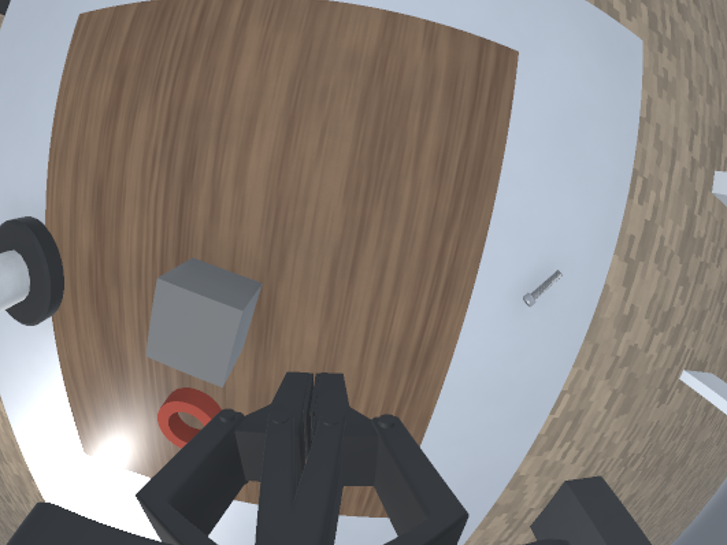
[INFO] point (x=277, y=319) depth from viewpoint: 22 centimetres.
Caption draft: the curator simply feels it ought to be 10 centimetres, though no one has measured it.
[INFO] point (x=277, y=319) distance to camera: 22 centimetres.
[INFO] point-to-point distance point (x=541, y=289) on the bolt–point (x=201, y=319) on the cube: 22 centimetres.
